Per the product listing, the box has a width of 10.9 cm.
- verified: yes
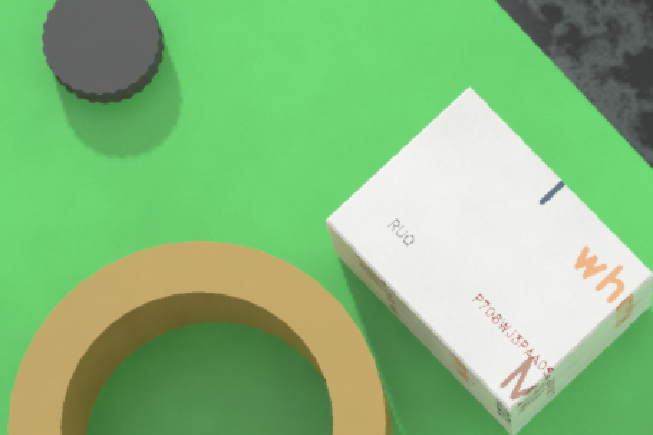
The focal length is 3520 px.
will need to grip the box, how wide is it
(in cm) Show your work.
Physical span ≈ 10.9 cm (as stated)
Answer: 10.9 cm
